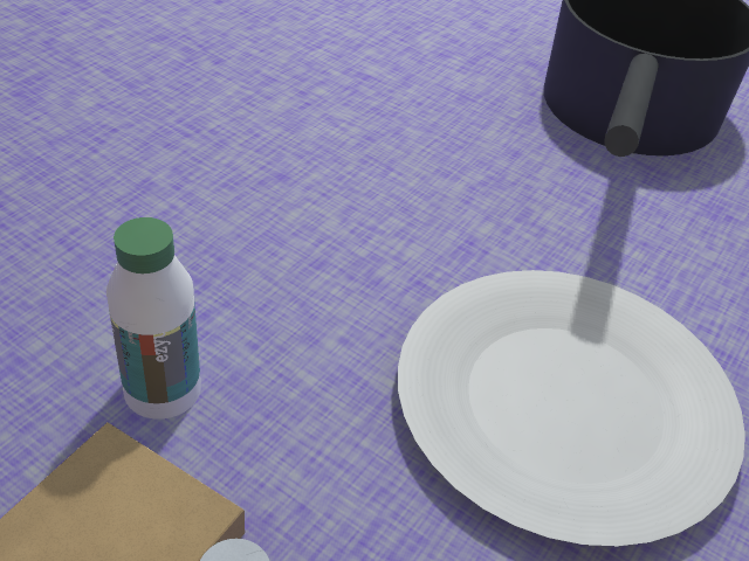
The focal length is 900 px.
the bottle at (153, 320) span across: 1.7in
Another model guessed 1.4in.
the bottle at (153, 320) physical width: 1.7in
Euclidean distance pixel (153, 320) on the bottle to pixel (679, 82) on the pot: 18.8in
